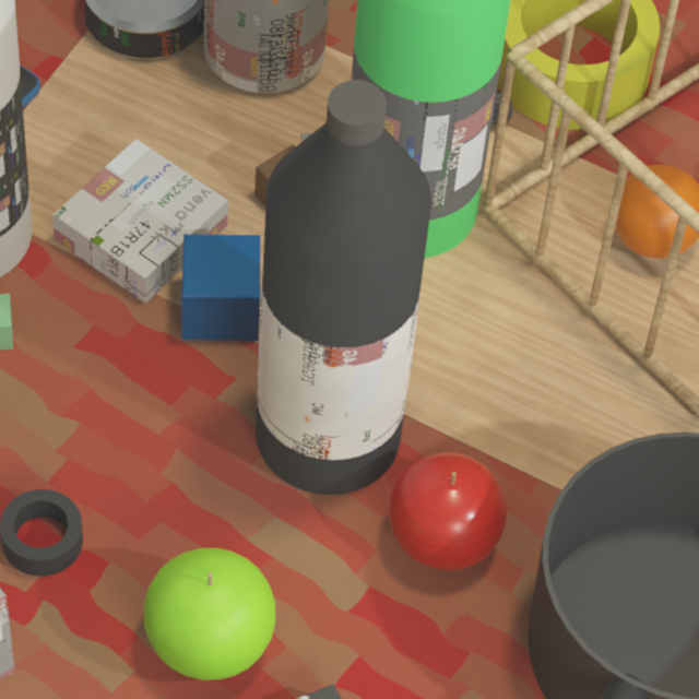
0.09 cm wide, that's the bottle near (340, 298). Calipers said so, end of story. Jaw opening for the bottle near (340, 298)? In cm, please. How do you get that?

0.09 cm can't be right, so I'll go by the picture.
Distance from the camera ≈ 142.3 cm
Edge pixels: (263, 283), (420, 291)
Size in the image = √((420 − 263)² + (291 − 283)²) = 157 px
Focal length ≈ 2610 px
Actual size = distance from the camera × size in the image / focal length = 142.3 × 157 / 2610 = 8.6 cm
